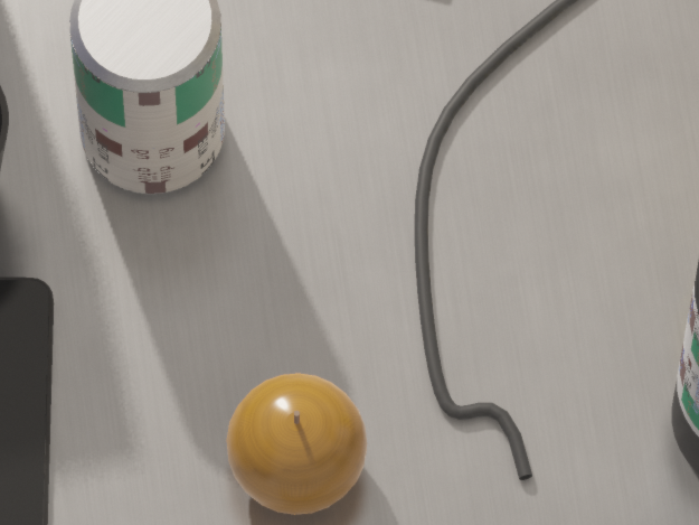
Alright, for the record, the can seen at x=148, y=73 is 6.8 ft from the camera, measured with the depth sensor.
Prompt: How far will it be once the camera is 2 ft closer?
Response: 4.8 ft.

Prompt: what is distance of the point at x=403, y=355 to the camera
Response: 7 ft.

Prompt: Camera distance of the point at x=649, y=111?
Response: 7.2 ft.

